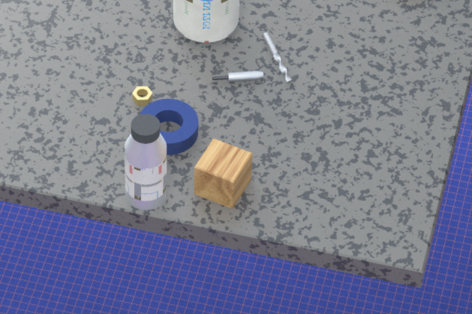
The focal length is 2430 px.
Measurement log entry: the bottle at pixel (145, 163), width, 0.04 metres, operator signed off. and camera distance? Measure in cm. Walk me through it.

Real size ≈ 4.0 cm (your figure)
Edge pixels: (124, 161), (166, 161)
Apparent size = 166 − 124 = 42 px
Depth = focal length × real size ÷ apparent size = 2430 × 4.0 ÷ 42 = 231.4 cm
